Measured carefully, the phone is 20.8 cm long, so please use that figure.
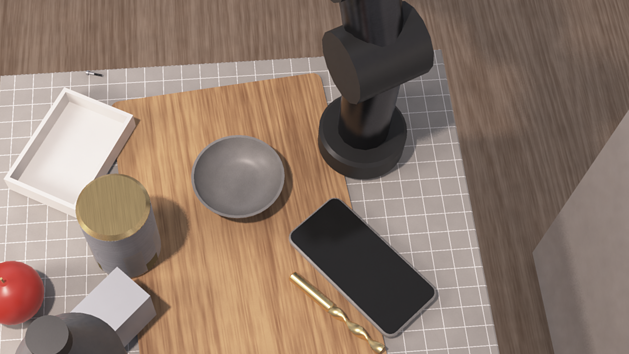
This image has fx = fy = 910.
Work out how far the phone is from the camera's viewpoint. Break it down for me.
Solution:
Real span ≈ 20.8 cm (your figure)
Edges: (310, 215), (414, 317)
Span in pixels = √((414 - 310)² + (317 - 215)²) = 146 px
Depth = focal length · real span / span in pixels = 910 · 20.8 / 146 = 129.6 cm
